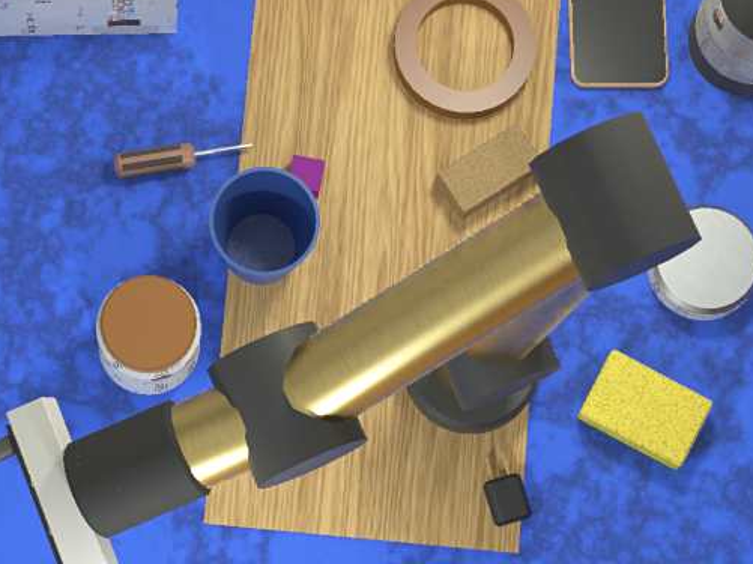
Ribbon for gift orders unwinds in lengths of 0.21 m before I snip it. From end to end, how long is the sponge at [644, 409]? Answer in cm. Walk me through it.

Depth ≈ 258.5 cm
Endpoints: (594, 383), (695, 437)
Size in the image = √((695 - 594)² + (437 - 383)²) = 115 px
Focal length ≈ 3450 px
Actual size = depth × size in the image / focal length = 258.5 × 115 / 3450 = 8.6 cm
